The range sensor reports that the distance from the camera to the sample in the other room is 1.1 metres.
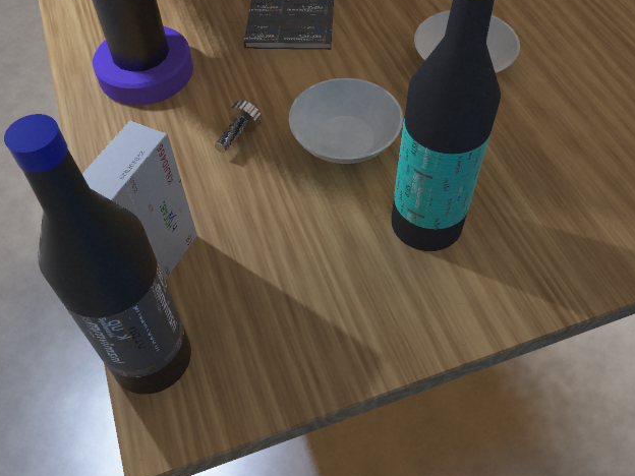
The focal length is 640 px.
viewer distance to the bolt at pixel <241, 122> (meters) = 0.743
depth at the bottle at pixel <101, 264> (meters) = 0.423
